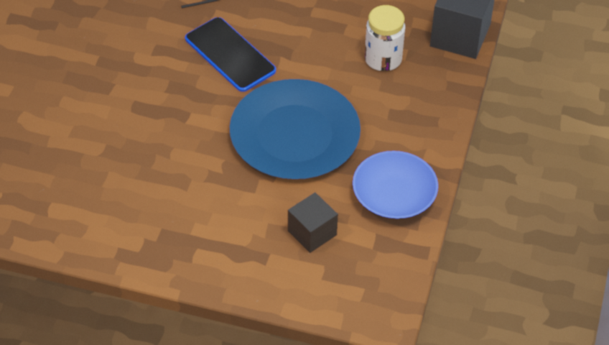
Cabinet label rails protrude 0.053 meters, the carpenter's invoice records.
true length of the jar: 0.1 meters.
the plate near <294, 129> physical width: 0.2 meters.
